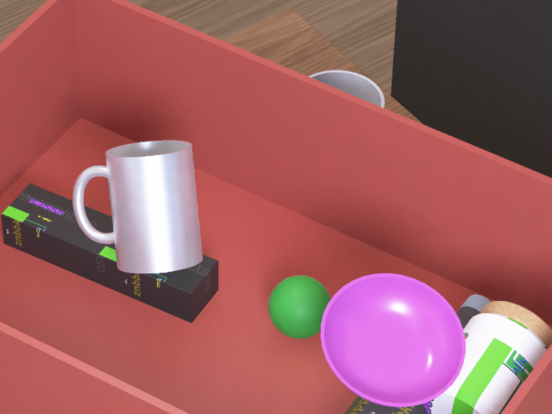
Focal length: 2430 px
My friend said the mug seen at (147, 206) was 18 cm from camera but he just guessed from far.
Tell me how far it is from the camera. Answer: 211 cm
